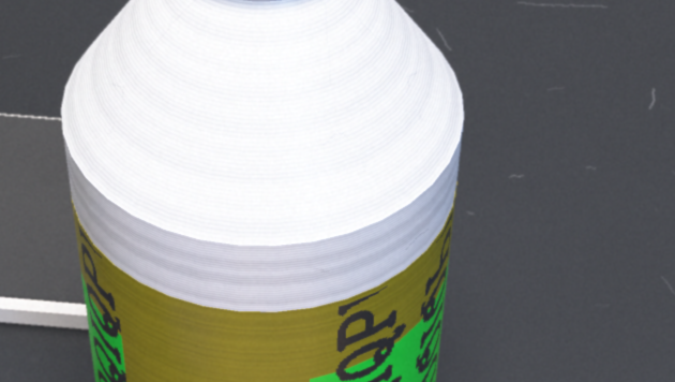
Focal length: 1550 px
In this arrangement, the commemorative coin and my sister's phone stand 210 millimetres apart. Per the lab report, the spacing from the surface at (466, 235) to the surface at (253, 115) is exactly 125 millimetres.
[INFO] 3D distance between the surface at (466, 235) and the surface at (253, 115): 125 millimetres
